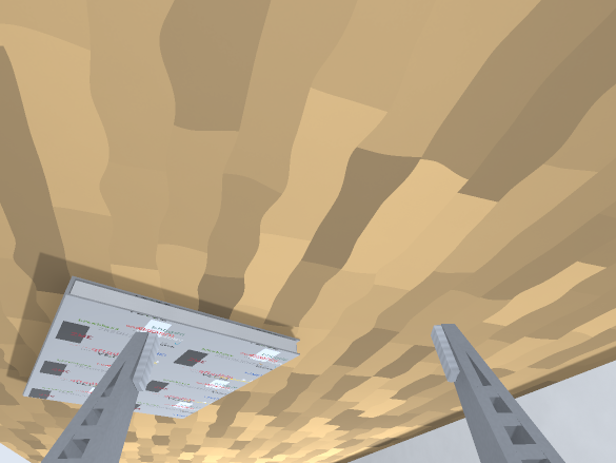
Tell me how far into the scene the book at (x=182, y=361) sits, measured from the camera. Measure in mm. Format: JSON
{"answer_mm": 270}
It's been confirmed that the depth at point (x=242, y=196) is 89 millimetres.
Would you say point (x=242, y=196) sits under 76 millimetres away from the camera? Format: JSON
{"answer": false}
